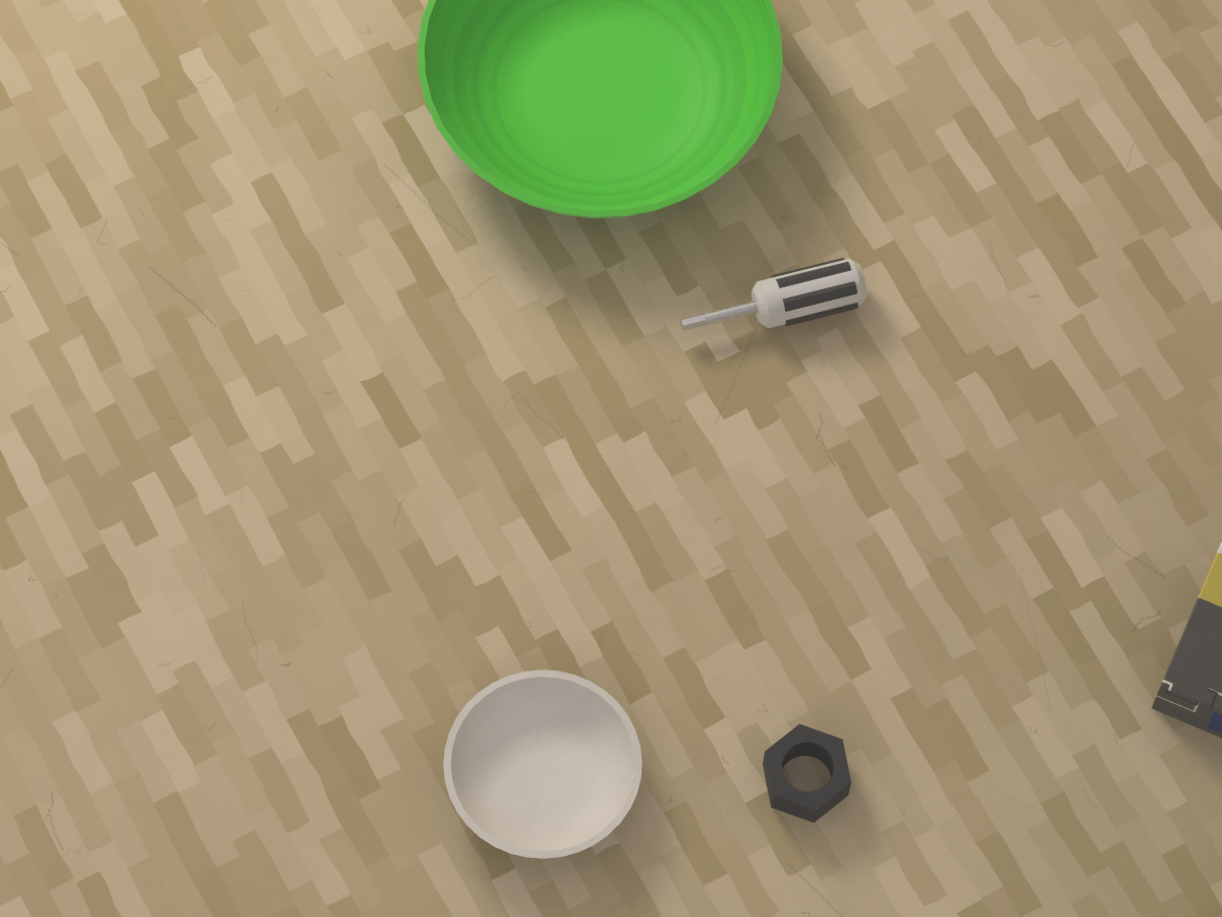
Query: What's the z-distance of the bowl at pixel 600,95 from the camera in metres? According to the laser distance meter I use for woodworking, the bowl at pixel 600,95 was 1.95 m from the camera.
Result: 1.95
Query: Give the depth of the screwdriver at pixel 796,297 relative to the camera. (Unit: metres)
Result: 1.89
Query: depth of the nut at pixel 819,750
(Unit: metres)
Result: 1.81
